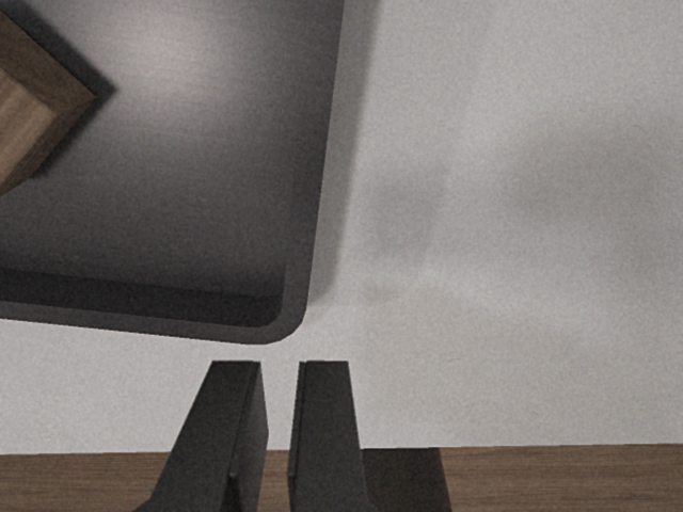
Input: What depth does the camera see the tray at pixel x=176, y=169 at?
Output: 4.9 inches
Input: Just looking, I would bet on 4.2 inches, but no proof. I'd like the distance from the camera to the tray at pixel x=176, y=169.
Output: 4.9 inches
